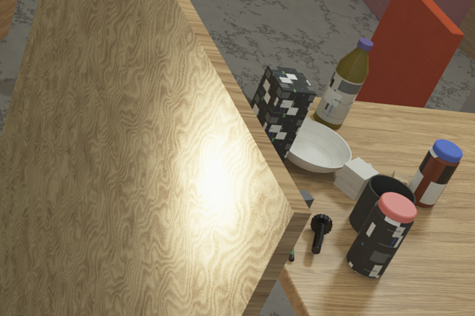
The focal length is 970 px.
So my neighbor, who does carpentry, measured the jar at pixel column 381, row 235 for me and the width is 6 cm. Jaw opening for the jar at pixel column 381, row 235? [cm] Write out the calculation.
Physical span = 6.0 cm, as given
Answer: 6.0 cm
